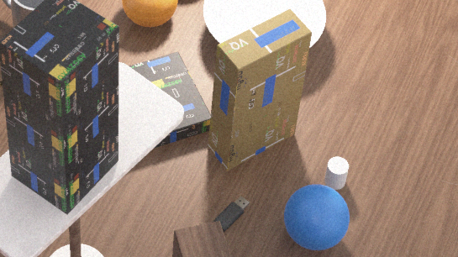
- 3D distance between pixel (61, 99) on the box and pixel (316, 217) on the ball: 41.4 cm
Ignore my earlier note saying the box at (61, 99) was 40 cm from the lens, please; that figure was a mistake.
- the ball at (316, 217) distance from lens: 136.3 cm
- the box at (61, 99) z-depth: 105.8 cm
